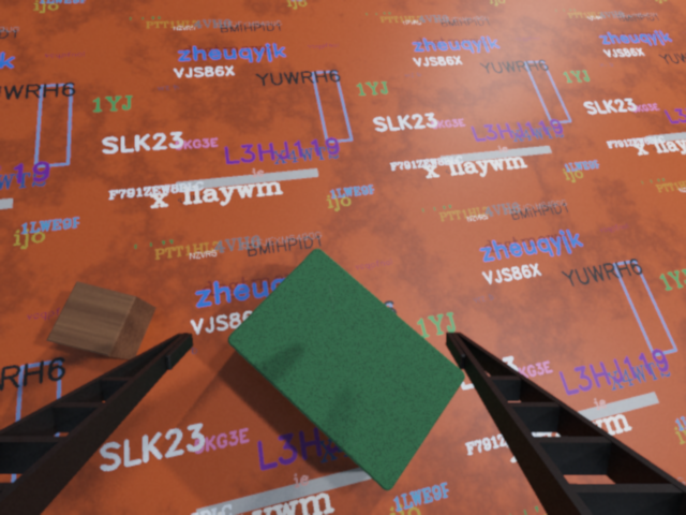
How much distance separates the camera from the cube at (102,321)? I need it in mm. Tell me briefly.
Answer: About 180 millimetres.
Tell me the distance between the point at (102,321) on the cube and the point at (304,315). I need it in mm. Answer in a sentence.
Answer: It comes to 100 millimetres.
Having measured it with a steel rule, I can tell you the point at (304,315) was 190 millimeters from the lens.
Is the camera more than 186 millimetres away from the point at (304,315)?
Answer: Yes
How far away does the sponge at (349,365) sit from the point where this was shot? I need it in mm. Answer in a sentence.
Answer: The depth is 185 millimetres.
